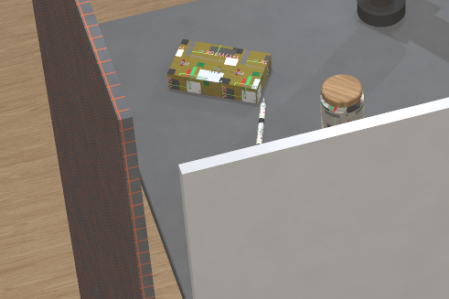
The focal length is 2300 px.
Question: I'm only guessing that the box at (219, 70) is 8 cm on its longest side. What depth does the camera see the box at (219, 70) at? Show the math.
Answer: Actual span ≈ 16.7 cm
Edge pixels: (172, 63), (267, 79)
Span in pixels = sqrt((267 - 172)^2 + (79 - 63)^2) = 96 px
Depth = focal length * actual span / span in pixels = 2300 * 16.7 / 96 = 400.1 cm
